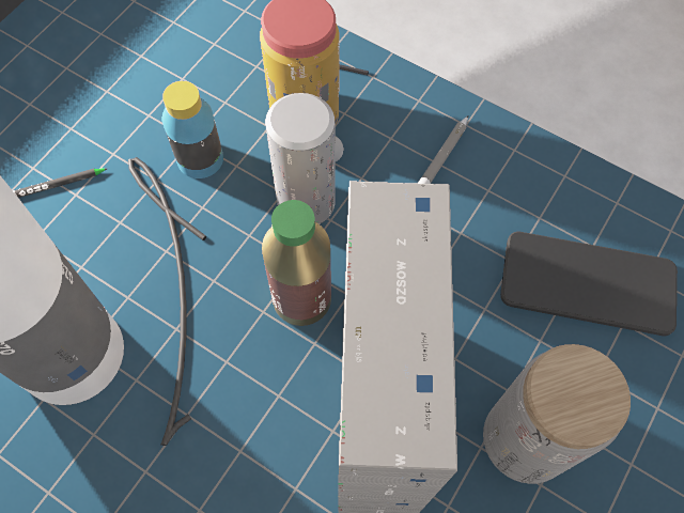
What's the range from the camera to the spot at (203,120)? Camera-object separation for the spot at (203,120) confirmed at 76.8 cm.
76.8 cm
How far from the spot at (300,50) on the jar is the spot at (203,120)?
12.7 cm
